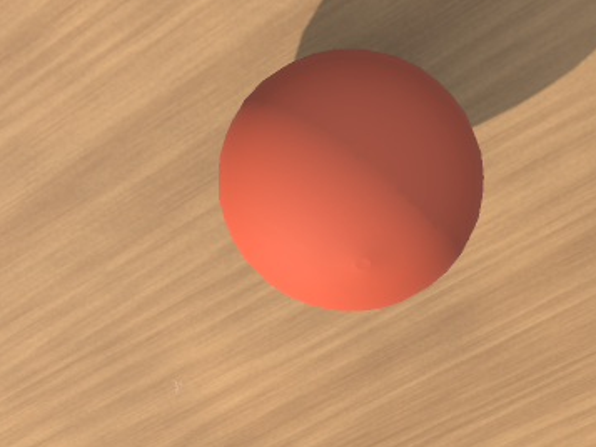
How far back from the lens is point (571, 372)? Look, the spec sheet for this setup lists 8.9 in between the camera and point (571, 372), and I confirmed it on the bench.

8.9 in

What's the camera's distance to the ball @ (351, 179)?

5.9 in

